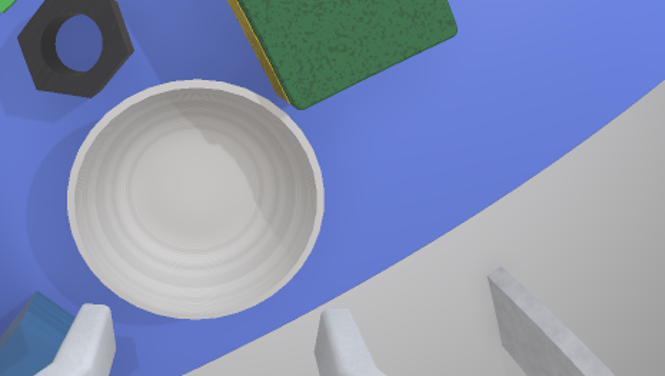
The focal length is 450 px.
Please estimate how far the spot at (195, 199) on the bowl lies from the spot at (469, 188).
141 mm
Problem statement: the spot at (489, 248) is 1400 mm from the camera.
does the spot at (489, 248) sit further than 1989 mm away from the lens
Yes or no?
No
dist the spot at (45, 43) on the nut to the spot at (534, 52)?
226 mm
